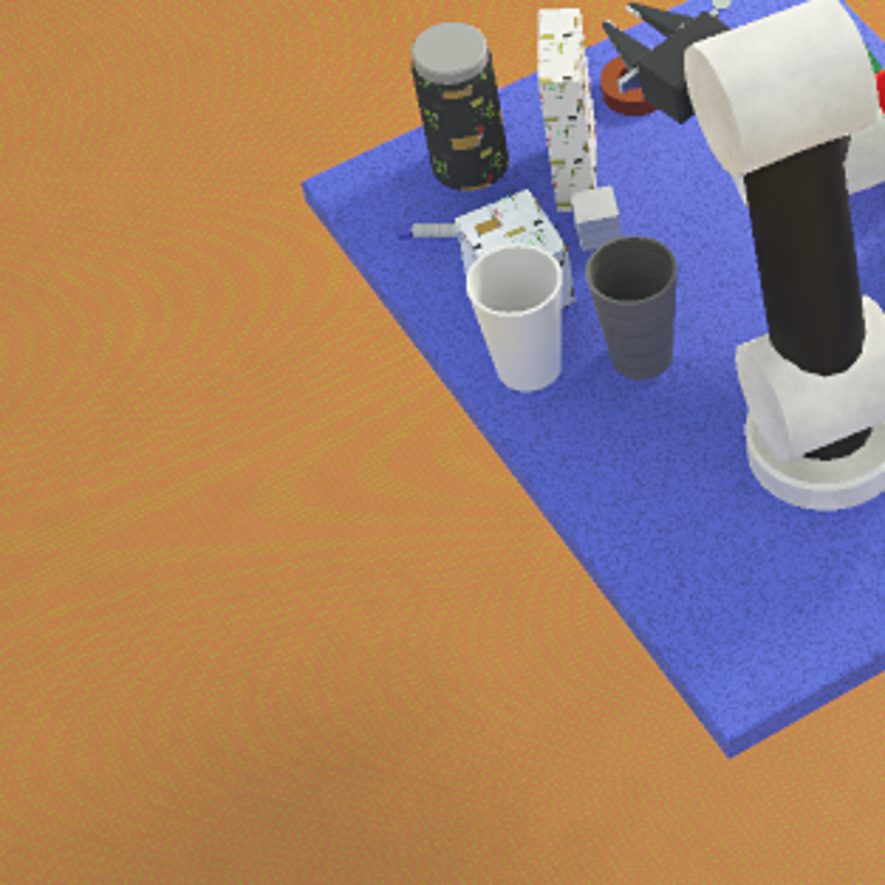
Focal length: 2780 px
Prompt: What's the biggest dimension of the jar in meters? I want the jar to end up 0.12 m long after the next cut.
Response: About 0.16 m.

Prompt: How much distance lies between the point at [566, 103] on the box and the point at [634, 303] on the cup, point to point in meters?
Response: About 0.22 m.

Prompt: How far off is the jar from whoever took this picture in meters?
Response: About 2.47 m.

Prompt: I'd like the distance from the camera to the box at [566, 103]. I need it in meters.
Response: About 2.44 m.

